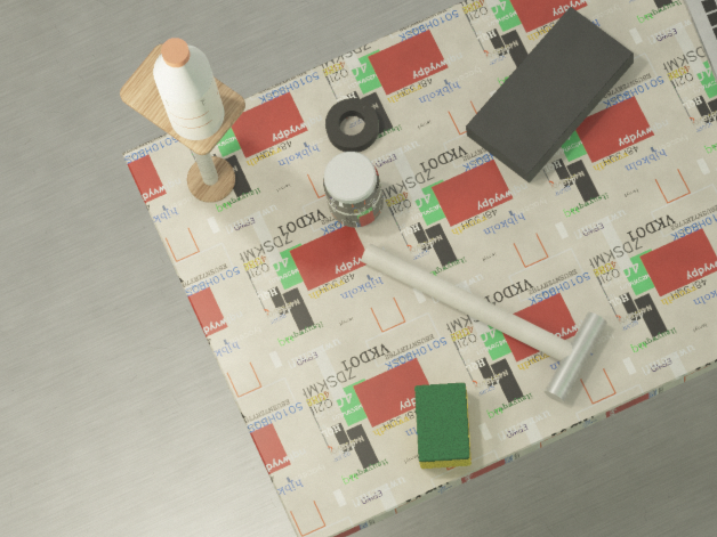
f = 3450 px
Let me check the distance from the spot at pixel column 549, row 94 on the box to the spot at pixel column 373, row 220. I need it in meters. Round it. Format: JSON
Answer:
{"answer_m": 0.3}
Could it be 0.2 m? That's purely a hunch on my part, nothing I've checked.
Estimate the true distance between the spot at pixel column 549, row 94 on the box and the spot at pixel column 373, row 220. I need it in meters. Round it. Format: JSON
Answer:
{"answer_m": 0.3}
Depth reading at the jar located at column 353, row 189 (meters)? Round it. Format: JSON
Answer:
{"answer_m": 4.1}
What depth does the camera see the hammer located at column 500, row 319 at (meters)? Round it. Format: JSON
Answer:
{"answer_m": 4.1}
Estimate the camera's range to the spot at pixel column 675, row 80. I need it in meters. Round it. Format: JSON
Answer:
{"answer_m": 4.2}
